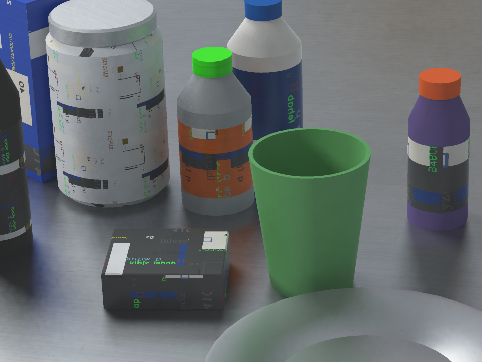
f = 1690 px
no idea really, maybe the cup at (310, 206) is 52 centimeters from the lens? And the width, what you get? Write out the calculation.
Distance: about 115.0 cm
Edges: (259, 218), (363, 201)
Size in the image = sqrt((363 - 259)^2 + (218 - 201)^2) = 105 px
Real size = distance * size in the image / focal length = 115.0 * 105 / 1690 = 7.1 cm
